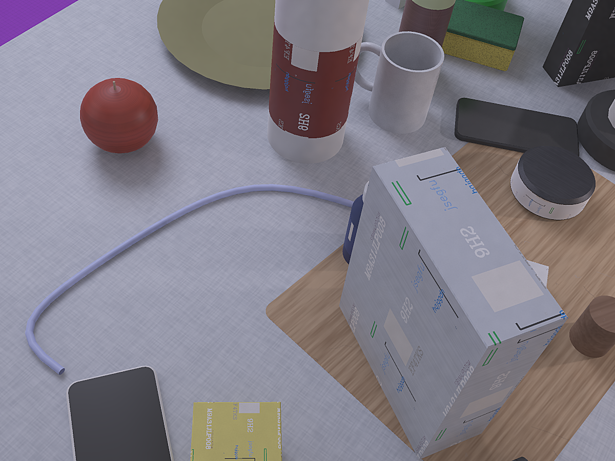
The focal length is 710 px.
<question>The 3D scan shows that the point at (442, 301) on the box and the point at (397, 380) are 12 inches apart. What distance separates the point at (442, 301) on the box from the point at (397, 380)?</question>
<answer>12 inches</answer>
